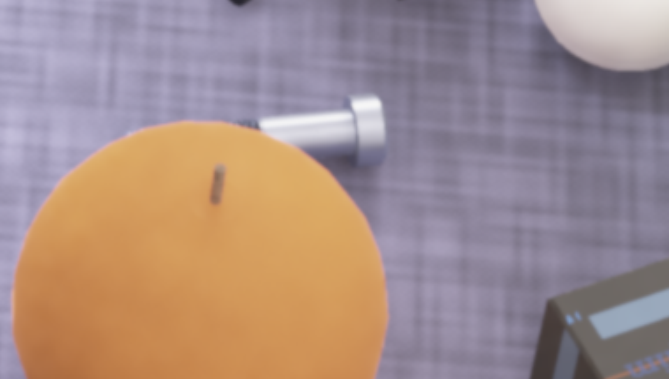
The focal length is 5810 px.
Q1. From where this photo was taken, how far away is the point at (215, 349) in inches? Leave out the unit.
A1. 44.7

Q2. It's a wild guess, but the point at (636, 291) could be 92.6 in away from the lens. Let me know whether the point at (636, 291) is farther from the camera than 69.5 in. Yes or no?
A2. no

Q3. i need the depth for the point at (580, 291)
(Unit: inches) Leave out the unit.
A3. 46.6

